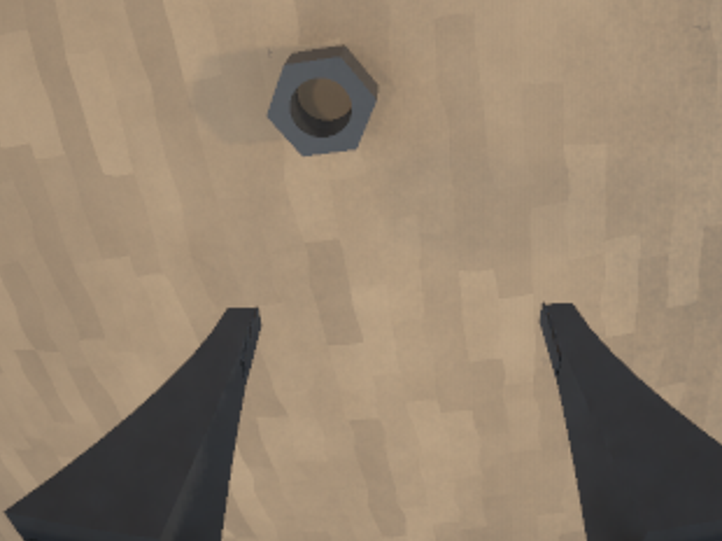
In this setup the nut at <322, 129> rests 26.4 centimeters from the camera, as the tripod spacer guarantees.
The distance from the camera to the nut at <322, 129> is 26.4 centimeters.
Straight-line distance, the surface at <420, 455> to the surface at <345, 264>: 14.4 centimeters.
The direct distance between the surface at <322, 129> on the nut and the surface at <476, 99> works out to 6.7 centimeters.
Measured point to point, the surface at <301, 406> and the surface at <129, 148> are 17.3 centimeters apart.
